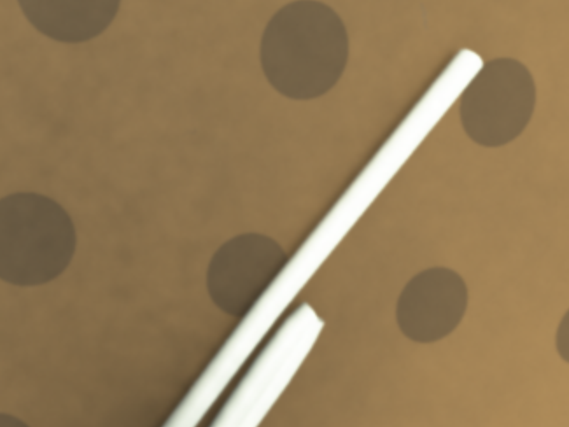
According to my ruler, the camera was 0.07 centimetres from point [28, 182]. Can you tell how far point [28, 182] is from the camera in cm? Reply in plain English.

I think there's been a mix-up: it looks like 13.3 centimetres, not 0.07 centimetres.

